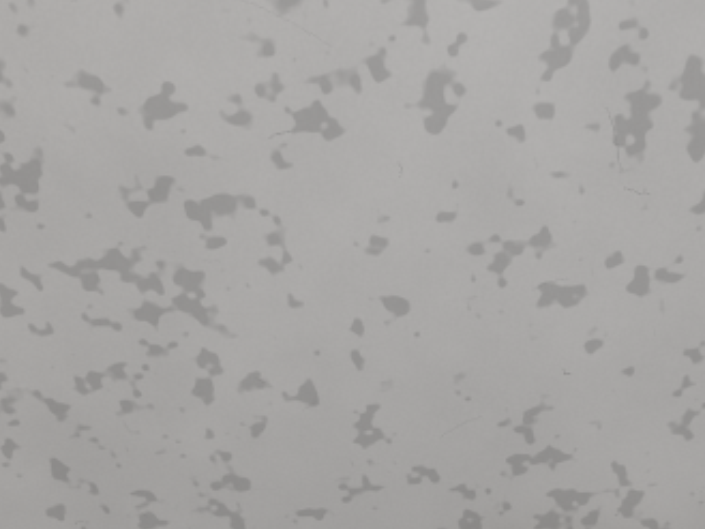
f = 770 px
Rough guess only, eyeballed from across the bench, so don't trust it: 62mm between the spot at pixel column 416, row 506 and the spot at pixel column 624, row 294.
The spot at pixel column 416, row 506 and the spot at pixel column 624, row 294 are 72mm apart.
